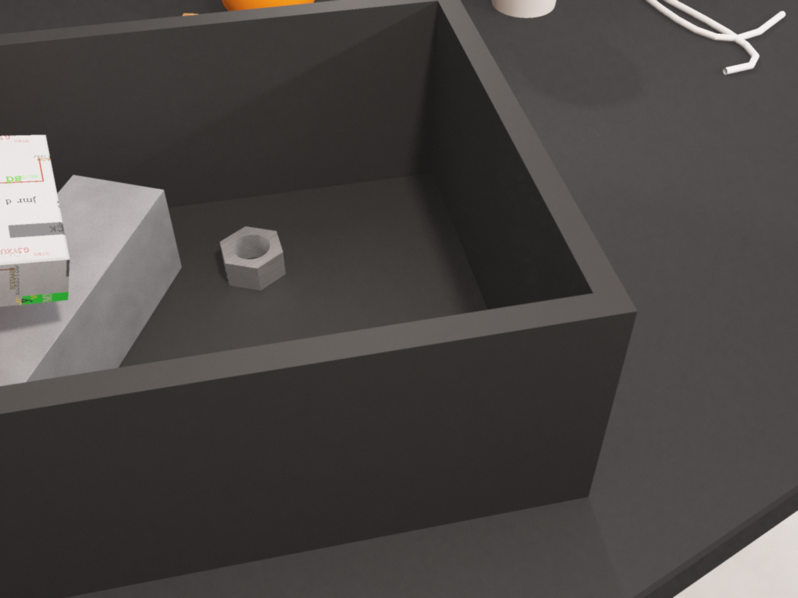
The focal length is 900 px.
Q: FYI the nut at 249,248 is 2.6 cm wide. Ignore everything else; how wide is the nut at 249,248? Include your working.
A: Actual size = 2.6 cm, as given
No estimate is needed, so the answer is 2.6 cm.
